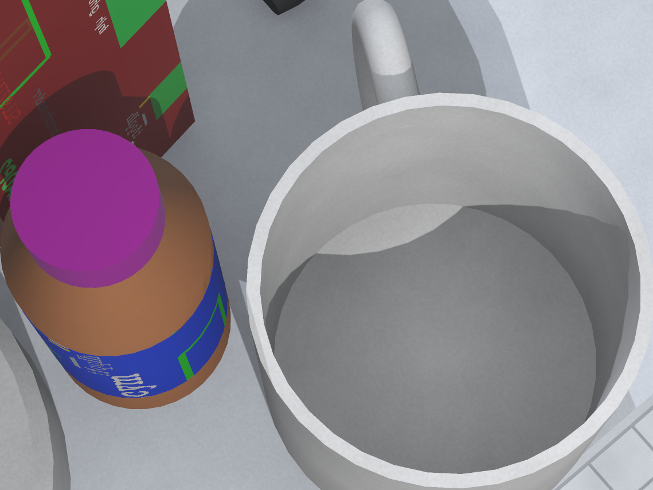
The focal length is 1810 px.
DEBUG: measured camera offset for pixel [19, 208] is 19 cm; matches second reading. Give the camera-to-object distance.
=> 19 cm.
